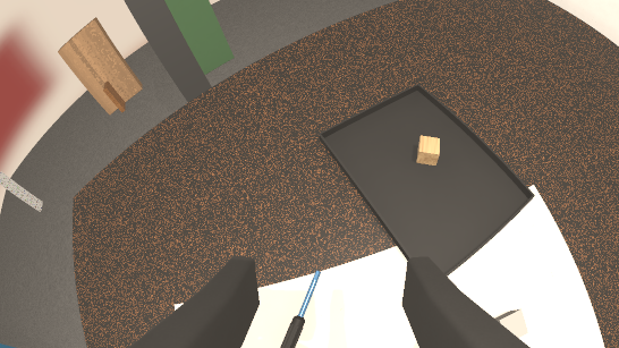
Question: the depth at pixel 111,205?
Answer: 40.1 cm

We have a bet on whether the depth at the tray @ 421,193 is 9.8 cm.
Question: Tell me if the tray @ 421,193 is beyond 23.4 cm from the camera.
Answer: yes

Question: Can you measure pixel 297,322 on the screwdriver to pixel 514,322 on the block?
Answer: 21.5 cm

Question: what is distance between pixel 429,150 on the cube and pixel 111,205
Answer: 52.6 cm

